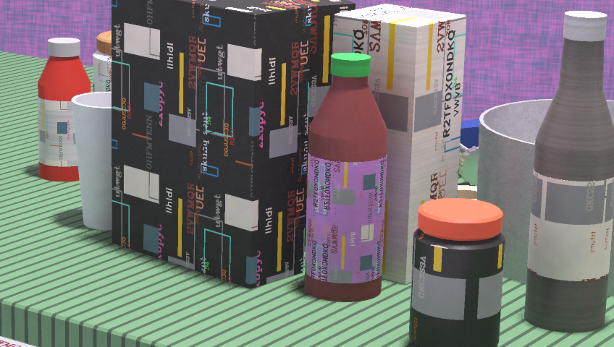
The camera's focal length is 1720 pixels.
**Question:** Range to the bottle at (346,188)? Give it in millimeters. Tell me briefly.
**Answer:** Approximately 1286mm.

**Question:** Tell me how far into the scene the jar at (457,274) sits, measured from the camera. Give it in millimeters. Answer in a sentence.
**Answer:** The camera is 1176mm from the jar at (457,274).

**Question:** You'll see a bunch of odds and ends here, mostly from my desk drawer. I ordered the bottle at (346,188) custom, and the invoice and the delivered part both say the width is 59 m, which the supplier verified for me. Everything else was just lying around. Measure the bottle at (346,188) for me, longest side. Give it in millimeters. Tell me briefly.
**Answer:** close to 190mm

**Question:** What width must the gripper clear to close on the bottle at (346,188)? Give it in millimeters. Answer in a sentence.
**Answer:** Roughly 59mm. The 59 m figure must have the wrong number or unit.

